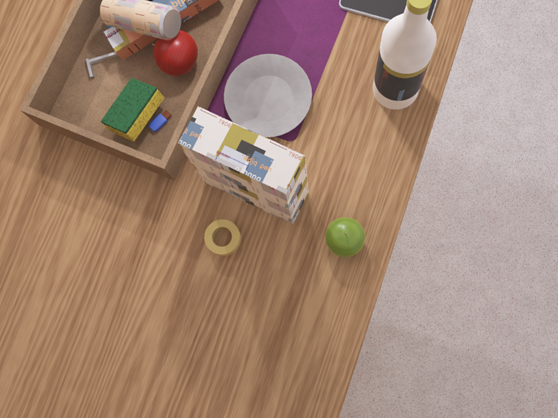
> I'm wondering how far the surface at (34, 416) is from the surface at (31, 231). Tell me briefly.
Going straight from the surface at (31, 231) to the surface at (34, 416) covers 11.6 inches.
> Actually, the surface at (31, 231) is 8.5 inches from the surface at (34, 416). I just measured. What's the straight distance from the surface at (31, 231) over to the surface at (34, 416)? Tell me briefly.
Taking depth into account, the surface at (31, 231) and the surface at (34, 416) are 8.5 inches apart.
